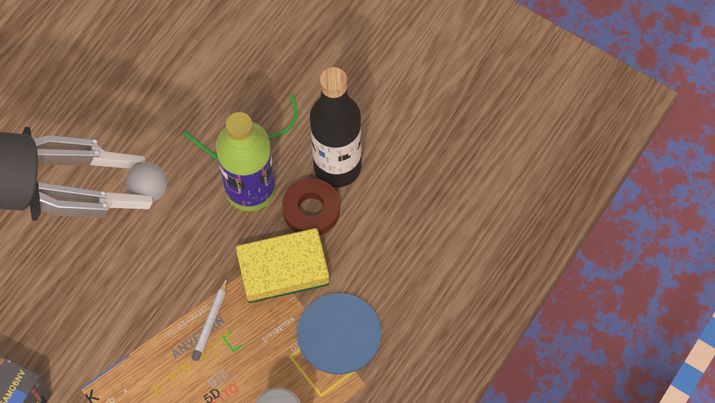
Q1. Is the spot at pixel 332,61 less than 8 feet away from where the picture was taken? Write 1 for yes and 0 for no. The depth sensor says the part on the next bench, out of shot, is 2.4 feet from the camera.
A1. 1

